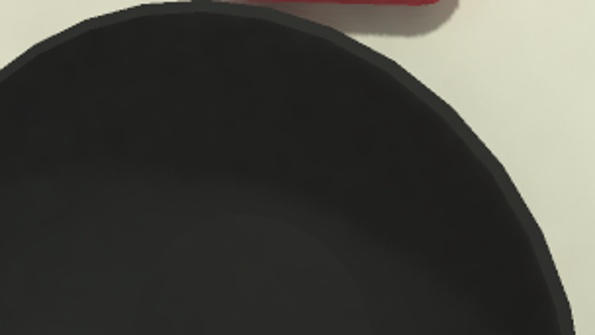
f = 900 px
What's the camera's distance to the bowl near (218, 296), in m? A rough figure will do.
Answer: 0.29
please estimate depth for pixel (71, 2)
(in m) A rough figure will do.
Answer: 0.3
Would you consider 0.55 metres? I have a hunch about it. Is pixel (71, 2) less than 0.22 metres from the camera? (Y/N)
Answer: N.
